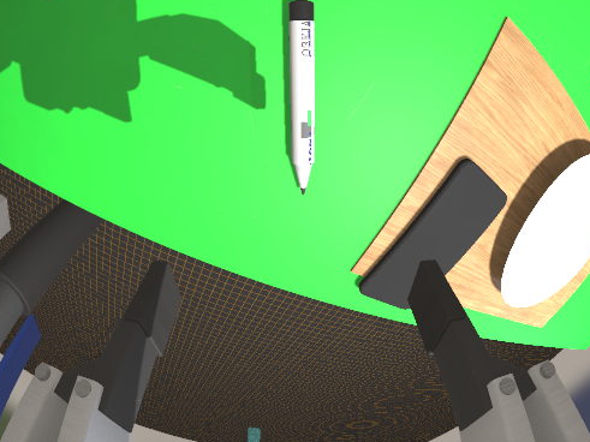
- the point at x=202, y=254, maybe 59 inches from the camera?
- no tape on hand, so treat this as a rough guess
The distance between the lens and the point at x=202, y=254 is 10 inches.
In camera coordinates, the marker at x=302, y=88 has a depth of 6 inches.
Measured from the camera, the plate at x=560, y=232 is 10 inches away.
